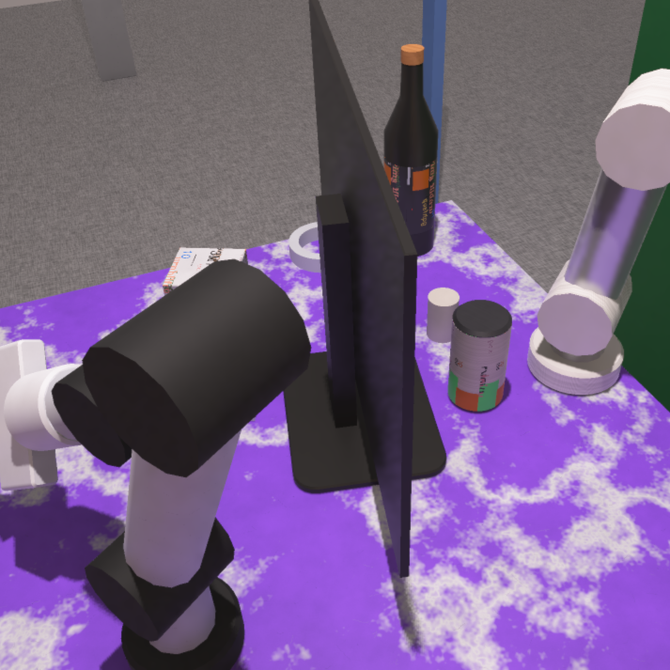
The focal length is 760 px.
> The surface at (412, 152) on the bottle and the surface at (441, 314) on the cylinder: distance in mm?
About 238 millimetres
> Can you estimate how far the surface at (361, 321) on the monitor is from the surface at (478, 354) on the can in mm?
About 183 millimetres
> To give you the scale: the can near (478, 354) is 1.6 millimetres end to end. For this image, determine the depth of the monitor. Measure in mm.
About 715 millimetres
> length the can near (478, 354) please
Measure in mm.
About 132 millimetres, going by the photo. Is 1.6 millimetres a typo?
